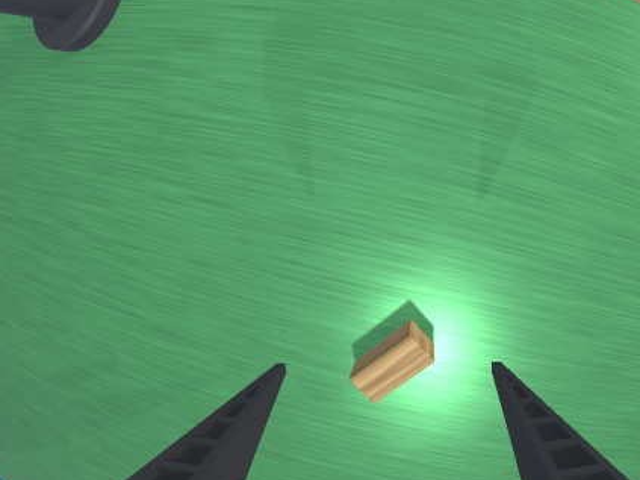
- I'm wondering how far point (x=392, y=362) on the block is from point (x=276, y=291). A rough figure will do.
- 9 cm
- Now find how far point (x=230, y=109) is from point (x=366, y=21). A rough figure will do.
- 10 cm
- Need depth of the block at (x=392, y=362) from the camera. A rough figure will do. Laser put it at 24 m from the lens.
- 24 m can't be right. It looks like about 24 cm.
